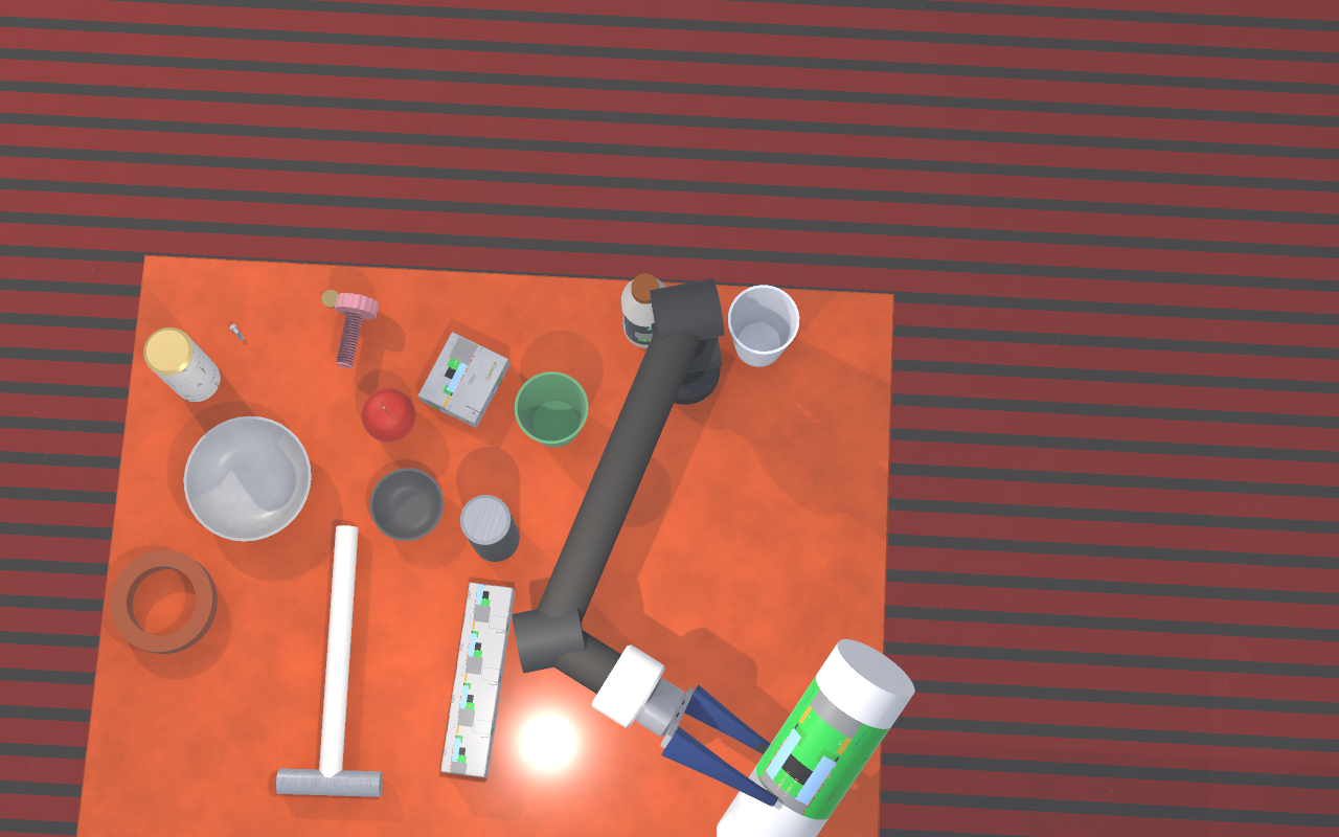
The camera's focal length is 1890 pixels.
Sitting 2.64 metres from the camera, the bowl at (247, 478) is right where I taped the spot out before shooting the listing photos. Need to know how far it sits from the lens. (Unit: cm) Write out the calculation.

Distance = 264.0 cm, as given
Answer: 264.0 cm
